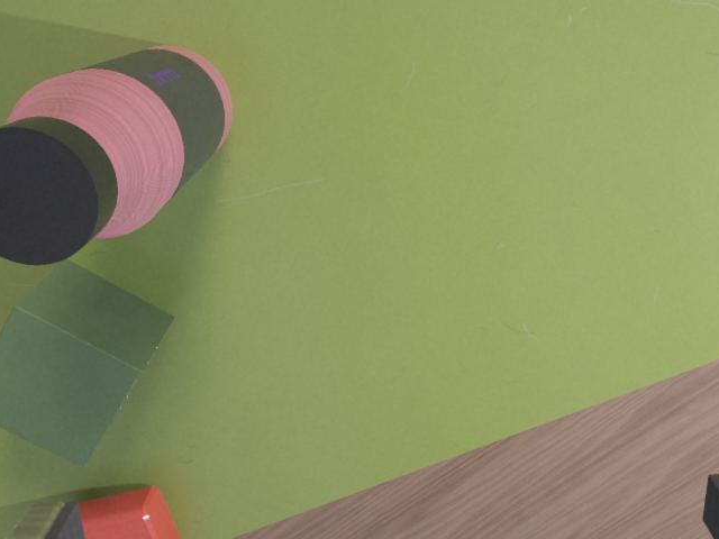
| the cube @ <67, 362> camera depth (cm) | 27 |
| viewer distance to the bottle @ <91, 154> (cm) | 17 |
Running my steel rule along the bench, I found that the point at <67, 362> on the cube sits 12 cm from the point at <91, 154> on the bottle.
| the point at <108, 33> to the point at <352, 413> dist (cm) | 17 |
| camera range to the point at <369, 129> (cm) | 29 |
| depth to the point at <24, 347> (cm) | 27 |
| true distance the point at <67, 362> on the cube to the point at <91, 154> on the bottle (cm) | 12 |
